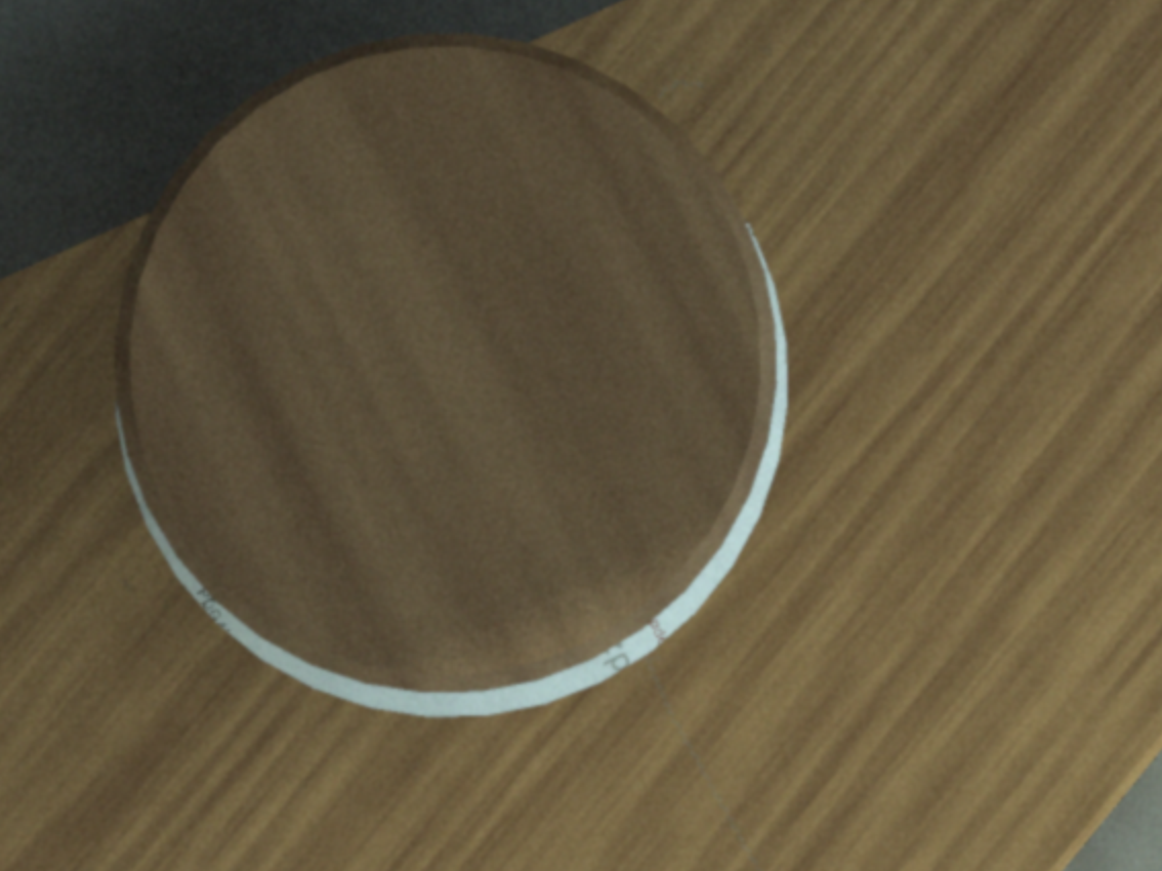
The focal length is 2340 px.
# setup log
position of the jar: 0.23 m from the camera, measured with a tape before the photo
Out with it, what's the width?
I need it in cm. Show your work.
Distance from the camera ≈ 23.0 cm (as stated)
Edge pixels: (115, 375), (785, 375)
Apparent size = 785 - 115 = 670 px
Actual size = distance from the camera * apparent size / focal length = 23.0 * 670 / 2340 = 6.6 cm
